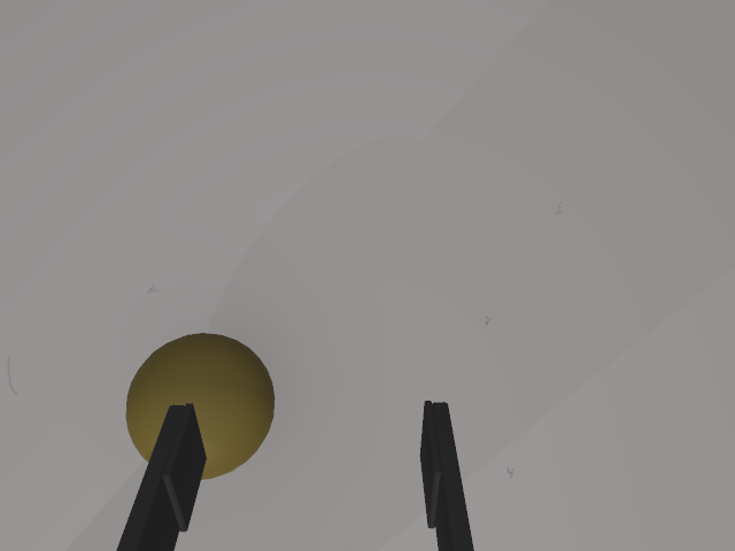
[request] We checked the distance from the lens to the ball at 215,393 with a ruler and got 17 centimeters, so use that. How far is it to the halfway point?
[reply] That comes to 8.5 centimeters.
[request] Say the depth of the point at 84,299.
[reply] That's 21.6 centimeters.
